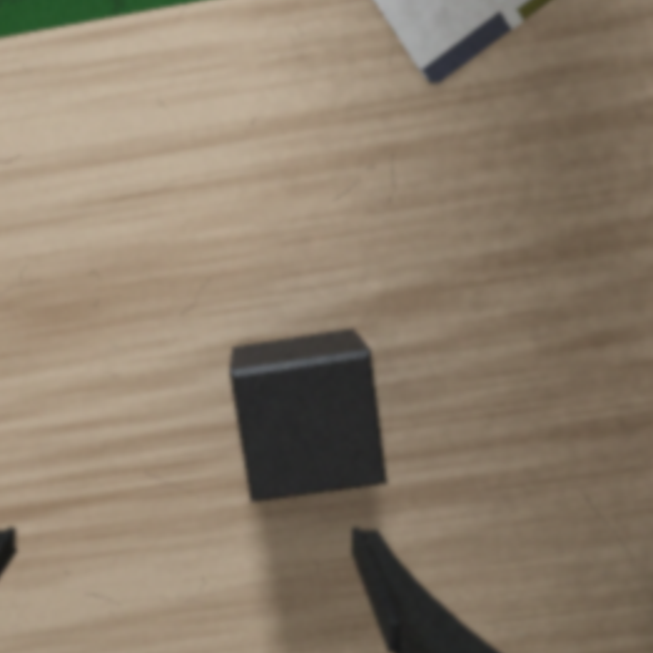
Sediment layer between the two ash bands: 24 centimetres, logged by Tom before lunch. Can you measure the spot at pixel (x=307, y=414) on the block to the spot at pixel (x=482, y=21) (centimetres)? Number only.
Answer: 12
